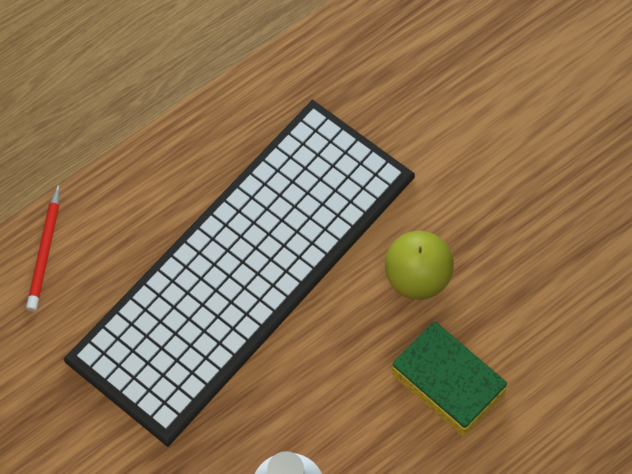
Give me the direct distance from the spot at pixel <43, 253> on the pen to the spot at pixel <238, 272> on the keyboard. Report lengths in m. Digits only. 0.19
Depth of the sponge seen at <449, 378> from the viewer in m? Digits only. 1.64
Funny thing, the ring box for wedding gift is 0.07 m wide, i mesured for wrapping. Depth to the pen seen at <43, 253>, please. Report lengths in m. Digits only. 1.73
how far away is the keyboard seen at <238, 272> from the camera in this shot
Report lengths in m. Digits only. 1.7
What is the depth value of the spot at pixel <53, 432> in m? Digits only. 1.66
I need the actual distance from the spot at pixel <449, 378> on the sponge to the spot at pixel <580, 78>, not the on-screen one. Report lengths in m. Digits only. 0.36
